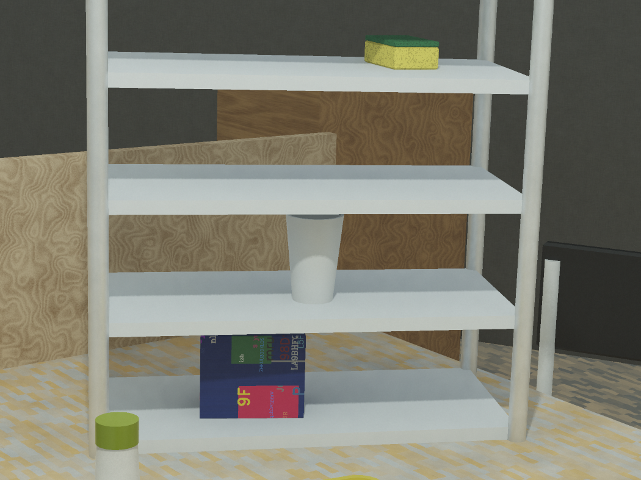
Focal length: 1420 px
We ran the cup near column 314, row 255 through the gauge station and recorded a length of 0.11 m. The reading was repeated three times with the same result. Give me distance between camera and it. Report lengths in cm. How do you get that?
Physical size = 11.0 cm, as given
Endpoints: (315, 214), (315, 304)
Size in pixels = 304 - 214 = 90 px
Depth = focal length * physical size / size in pixels = 1420 * 11.0 / 90 = 173.6 cm
